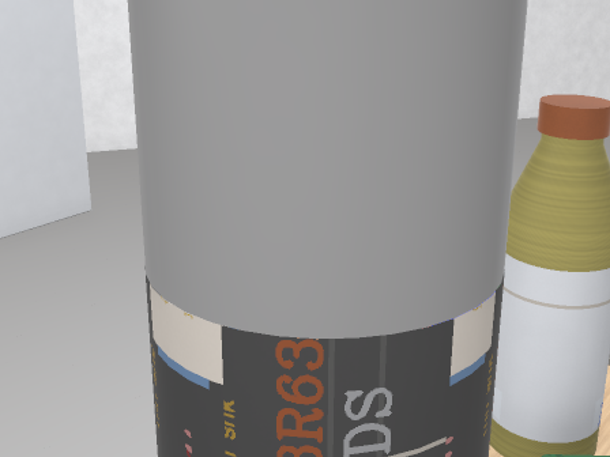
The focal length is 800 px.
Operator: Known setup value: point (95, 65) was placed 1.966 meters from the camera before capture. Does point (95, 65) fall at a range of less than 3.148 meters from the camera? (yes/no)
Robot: Yes
